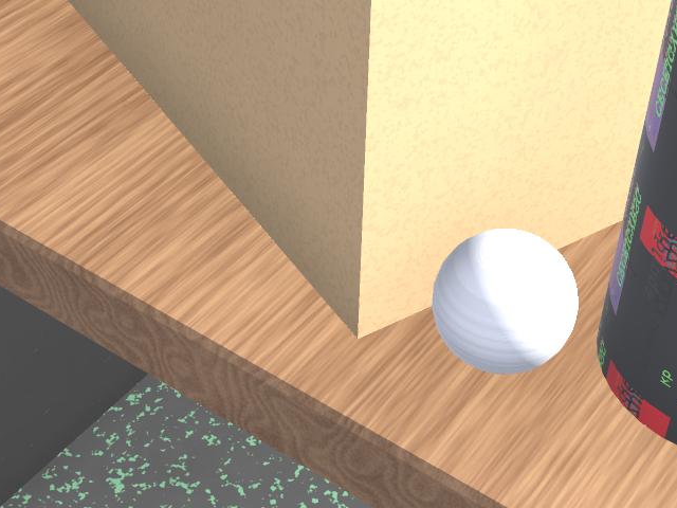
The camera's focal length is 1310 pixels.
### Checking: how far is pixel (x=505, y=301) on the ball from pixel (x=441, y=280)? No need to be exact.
around 0.02 m

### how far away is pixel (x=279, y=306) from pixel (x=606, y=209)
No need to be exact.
around 0.1 m

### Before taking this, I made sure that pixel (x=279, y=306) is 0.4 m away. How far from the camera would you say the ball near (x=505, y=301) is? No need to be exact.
around 0.35 m

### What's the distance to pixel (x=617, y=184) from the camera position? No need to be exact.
around 0.42 m

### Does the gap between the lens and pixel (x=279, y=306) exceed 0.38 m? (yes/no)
yes

